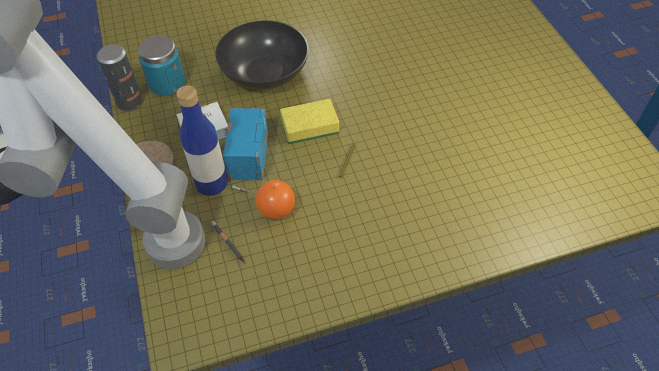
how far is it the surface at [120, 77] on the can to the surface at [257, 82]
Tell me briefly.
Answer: ~26 cm
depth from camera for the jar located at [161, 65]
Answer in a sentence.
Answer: It's roughly 119 cm from the lens.
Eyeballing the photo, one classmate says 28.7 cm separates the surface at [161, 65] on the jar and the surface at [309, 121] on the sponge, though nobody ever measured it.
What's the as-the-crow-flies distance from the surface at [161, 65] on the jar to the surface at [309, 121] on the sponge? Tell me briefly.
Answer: 31.2 cm or so.
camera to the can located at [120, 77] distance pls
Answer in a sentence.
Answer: It's 115.7 cm away.
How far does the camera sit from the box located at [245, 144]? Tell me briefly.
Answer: Maybe 108.4 cm.
